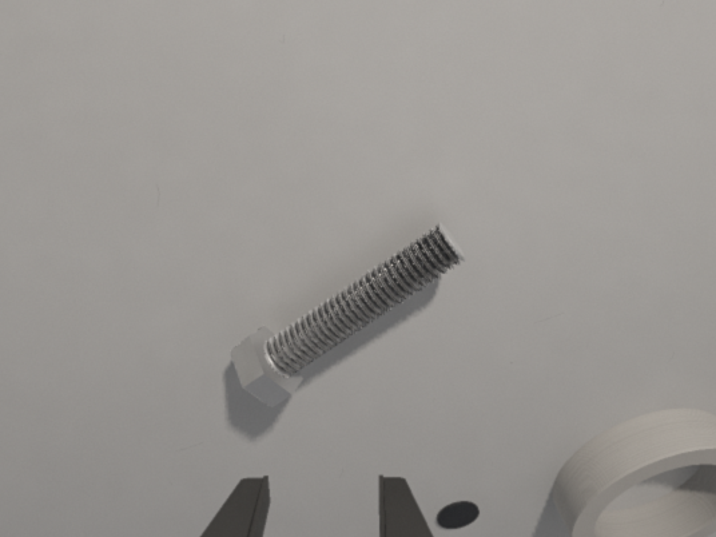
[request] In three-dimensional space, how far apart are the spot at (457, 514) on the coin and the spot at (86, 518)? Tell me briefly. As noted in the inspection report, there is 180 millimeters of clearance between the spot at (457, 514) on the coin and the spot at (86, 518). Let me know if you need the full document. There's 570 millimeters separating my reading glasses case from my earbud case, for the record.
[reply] 180 millimeters
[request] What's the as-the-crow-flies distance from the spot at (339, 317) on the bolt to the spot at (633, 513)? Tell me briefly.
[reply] It comes to 243 millimeters.
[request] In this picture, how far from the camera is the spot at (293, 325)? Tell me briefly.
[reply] 189 millimeters.
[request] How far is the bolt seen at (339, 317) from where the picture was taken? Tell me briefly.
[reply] The depth is 180 millimeters.
